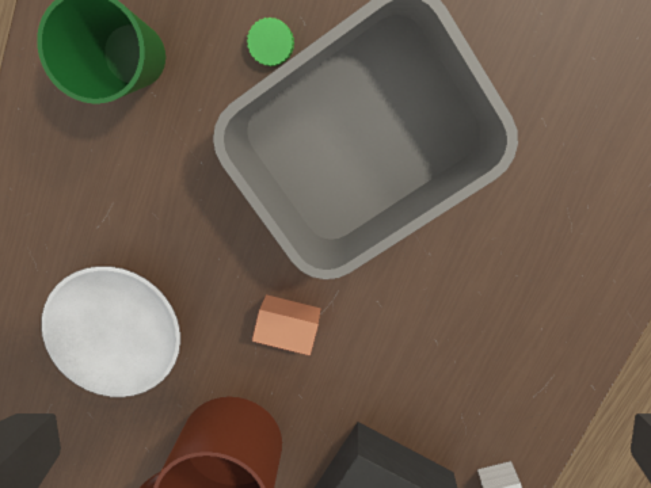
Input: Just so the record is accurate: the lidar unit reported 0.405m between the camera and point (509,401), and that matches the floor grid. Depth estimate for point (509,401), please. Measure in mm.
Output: The depth is 405mm.
